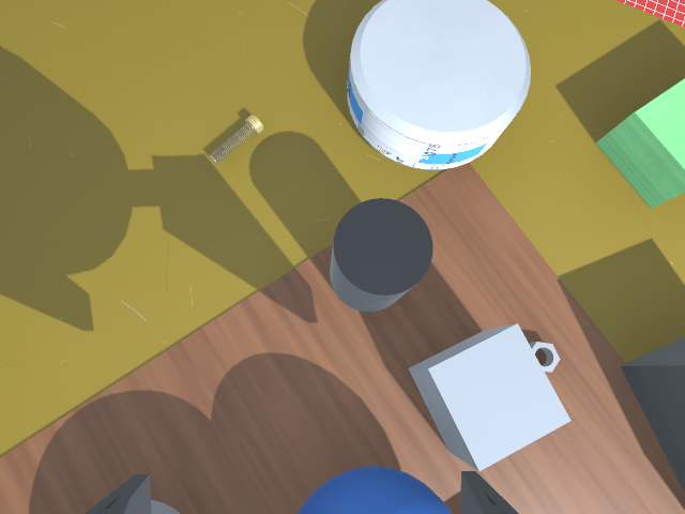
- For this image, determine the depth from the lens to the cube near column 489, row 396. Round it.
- around 7 inches
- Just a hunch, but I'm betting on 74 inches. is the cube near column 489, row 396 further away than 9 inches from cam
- no
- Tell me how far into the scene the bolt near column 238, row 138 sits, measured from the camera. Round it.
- around 9 inches
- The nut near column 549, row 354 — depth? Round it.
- around 8 inches
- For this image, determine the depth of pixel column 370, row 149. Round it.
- around 9 inches
